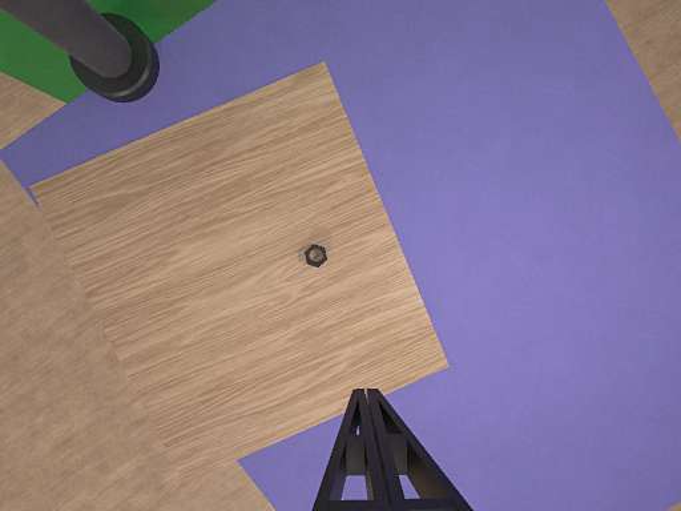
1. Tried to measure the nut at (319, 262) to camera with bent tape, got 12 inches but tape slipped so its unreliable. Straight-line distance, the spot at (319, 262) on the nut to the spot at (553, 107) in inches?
14.1 inches.
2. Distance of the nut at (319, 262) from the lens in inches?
16 inches.
